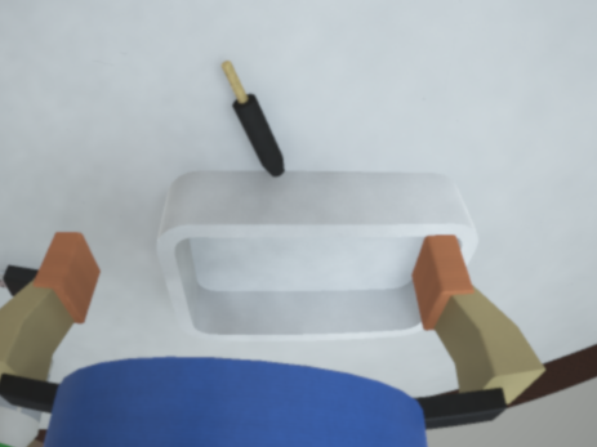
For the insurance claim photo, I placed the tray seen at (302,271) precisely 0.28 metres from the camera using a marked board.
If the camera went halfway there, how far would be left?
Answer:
0.14 metres
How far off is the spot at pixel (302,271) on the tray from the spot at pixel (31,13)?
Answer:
Approx. 0.21 metres
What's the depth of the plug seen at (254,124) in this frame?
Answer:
Approx. 0.19 metres
